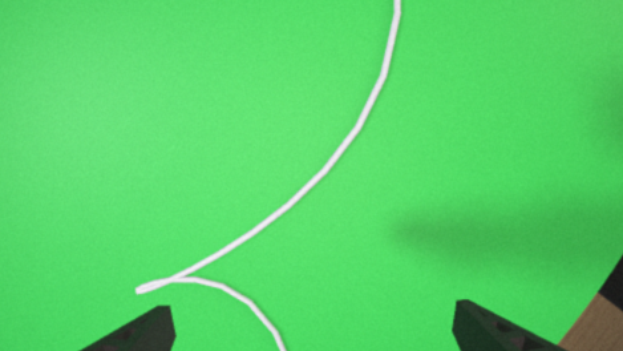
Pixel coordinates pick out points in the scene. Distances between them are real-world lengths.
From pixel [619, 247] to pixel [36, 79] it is 0.412 meters.
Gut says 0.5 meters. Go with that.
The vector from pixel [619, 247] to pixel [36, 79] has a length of 0.412 meters.
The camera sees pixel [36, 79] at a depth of 0.194 meters.
